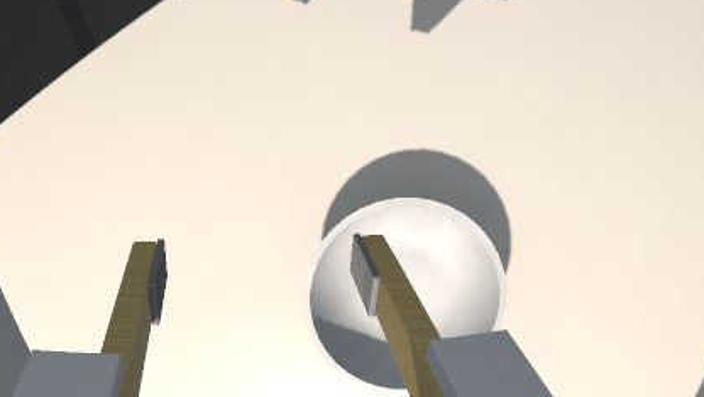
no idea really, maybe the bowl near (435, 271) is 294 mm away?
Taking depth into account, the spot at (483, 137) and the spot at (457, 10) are 60 mm apart.
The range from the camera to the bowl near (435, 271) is 238 mm.
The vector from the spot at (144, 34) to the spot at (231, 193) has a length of 96 mm.
